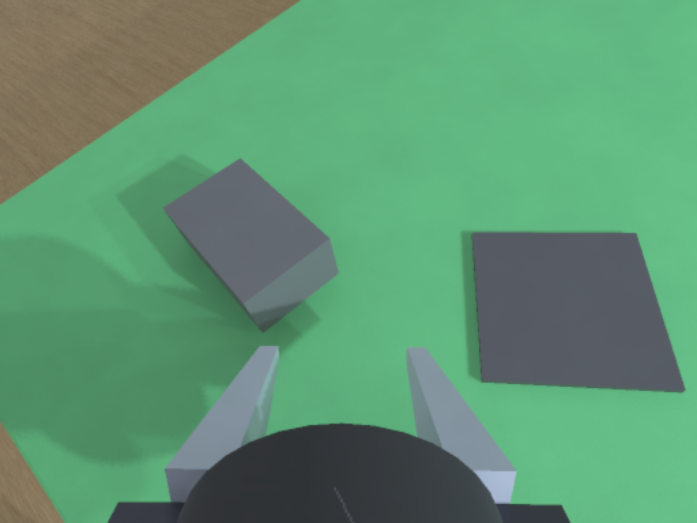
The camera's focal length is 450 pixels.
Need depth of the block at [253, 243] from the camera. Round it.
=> 20 cm
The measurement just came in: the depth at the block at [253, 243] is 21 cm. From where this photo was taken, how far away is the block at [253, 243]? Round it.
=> 21 cm
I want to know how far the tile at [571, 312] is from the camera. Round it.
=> 20 cm
